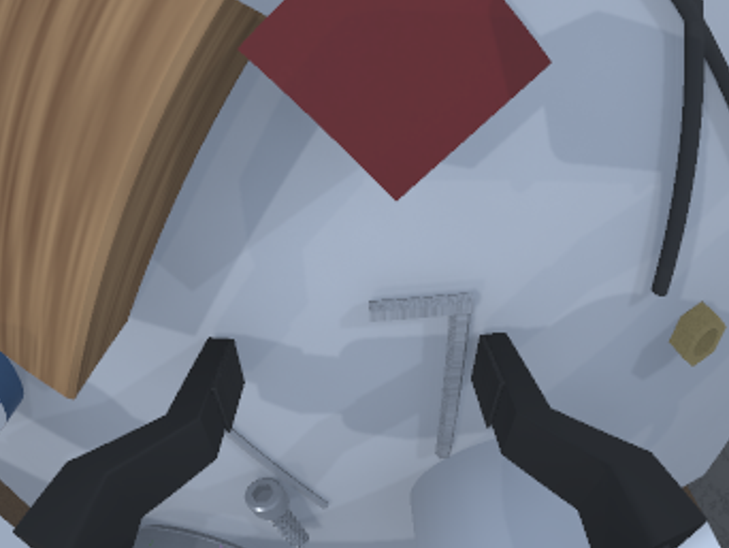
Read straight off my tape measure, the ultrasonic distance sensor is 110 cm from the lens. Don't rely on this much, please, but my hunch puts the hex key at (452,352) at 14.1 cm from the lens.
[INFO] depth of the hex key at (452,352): 10.2 cm
